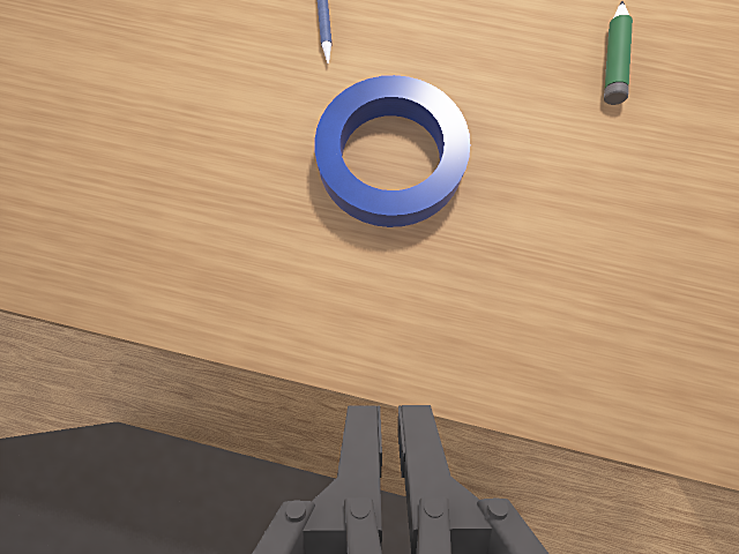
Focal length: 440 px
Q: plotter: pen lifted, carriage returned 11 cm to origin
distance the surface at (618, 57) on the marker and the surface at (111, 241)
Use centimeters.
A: 41.5cm
